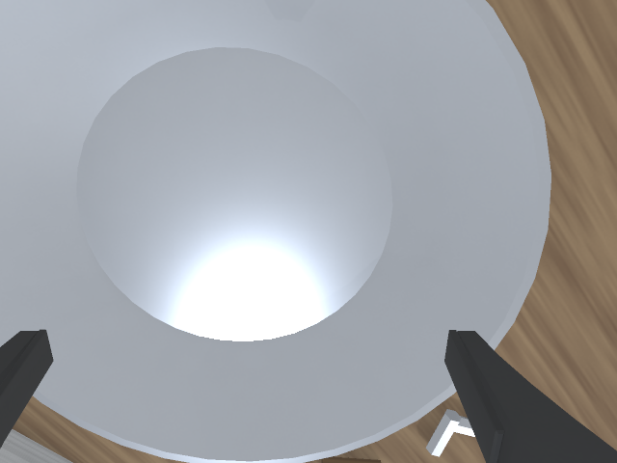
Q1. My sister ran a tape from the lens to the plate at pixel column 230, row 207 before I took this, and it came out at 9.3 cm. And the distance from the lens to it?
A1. 9.3 cm.

